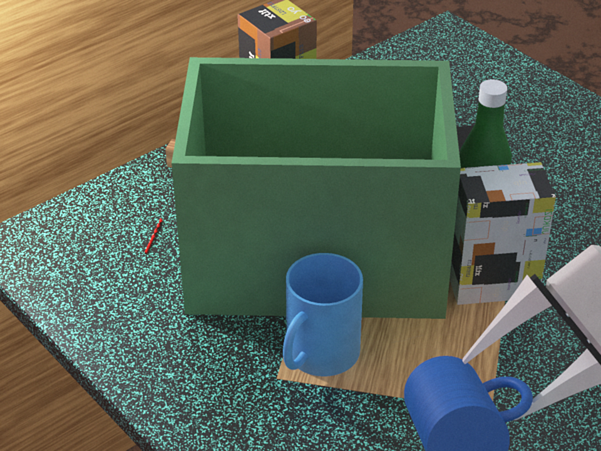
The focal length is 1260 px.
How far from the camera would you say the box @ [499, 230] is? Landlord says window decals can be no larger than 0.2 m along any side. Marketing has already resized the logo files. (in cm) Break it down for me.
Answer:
True size ≈ 10.5 cm
Endpoints: (454, 229), (548, 238)
Apparent size = sqrt((548 - 454)^2 + (238 - 229)^2) = 94 px
Distance = focal length * true size / apparent size = 1260 * 10.5 / 94 = 140.7 cm
